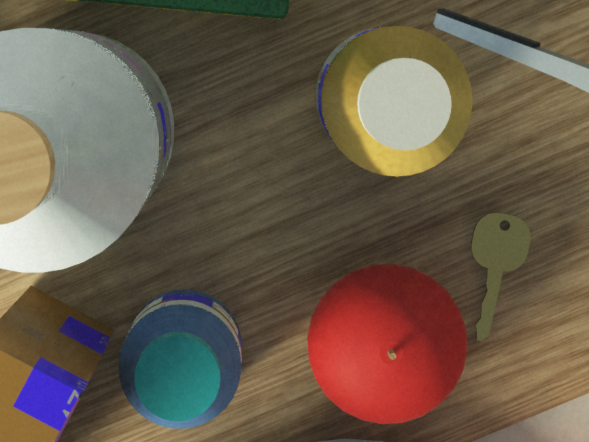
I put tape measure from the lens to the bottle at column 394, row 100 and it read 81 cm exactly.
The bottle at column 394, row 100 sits 81 cm from the camera.
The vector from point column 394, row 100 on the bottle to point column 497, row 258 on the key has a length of 16.6 cm.
